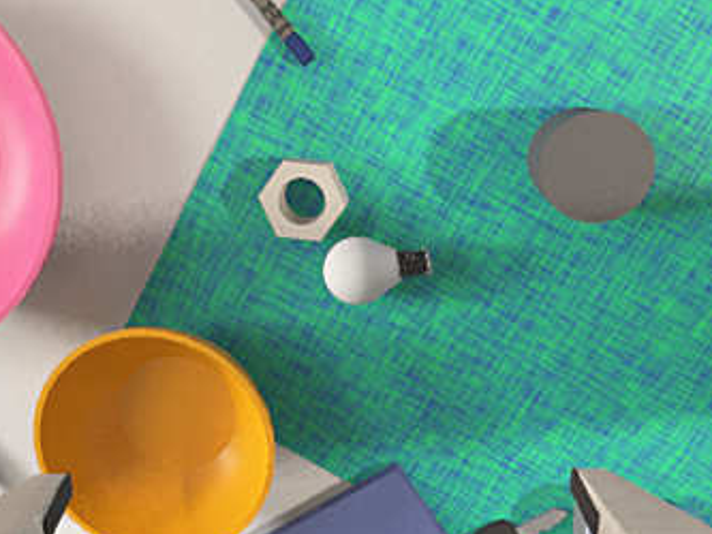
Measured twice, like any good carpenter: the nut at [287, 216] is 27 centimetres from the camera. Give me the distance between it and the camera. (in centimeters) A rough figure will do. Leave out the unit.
27
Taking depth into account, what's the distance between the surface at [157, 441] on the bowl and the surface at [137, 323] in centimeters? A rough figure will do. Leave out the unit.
5
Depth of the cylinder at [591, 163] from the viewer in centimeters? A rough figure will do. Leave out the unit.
24
